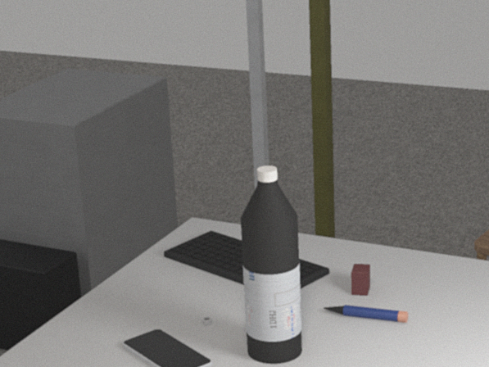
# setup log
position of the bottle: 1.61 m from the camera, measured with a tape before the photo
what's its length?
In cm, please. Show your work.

Distance from the camera = 161.0 cm (from the question)
Edge pixels: (267, 165), (274, 363)
Apparent size = √((274 − 267)² + (363 − 165)²) = 198 px
Focal length ≈ 1240 px
Physical size = distance from the camera × apparent size ÷ focal length = 161.0 × 198 ÷ 1240 = 25.7 cm
